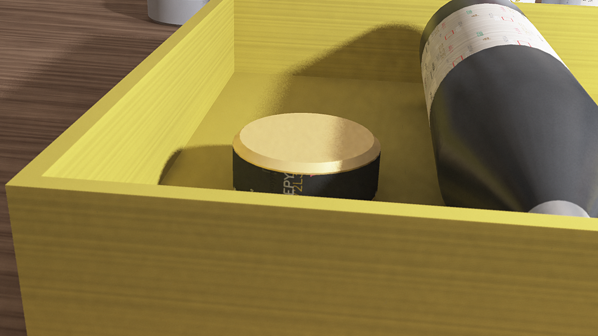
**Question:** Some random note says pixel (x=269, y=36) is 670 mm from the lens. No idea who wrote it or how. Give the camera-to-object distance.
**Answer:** 634 mm

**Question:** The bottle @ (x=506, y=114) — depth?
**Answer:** 338 mm

